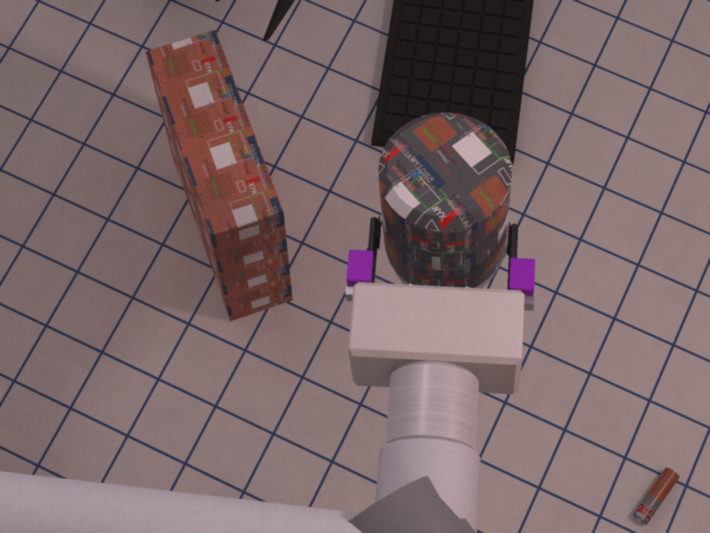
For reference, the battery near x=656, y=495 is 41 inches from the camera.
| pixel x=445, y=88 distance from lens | 45 inches. |
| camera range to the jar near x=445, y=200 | 29 inches. |
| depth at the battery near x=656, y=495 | 41 inches. |
